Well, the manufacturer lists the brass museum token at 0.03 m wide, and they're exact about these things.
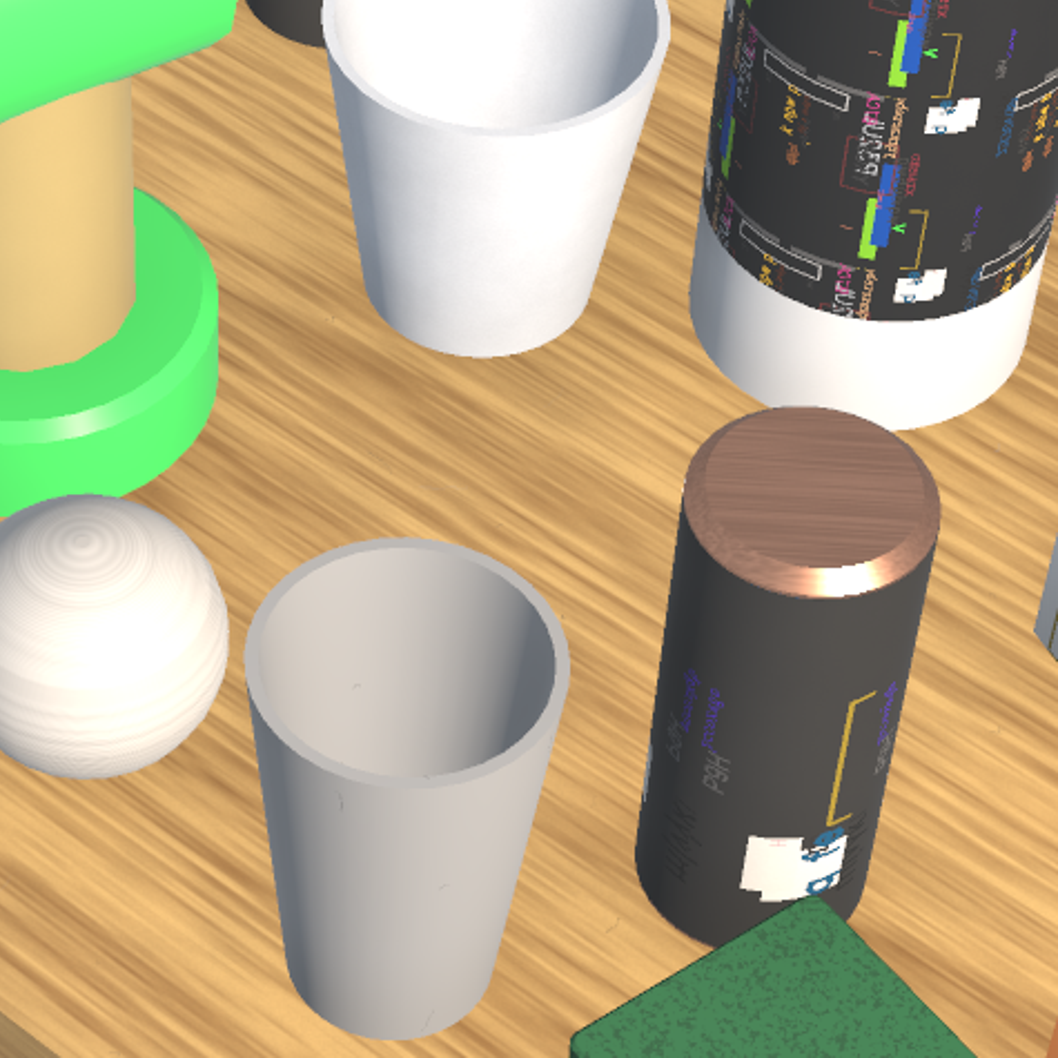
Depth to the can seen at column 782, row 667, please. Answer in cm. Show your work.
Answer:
Real size ≈ 5.2 cm
Opposite edges: (659, 663), (902, 696)
Size in pixels = √((902 - 659)² + (696 - 663)²) = 245 px
Focal length ≈ 3970 px
Depth = focal length · real size / size in pixels = 3970 · 5.2 / 245 = 84.3 cm
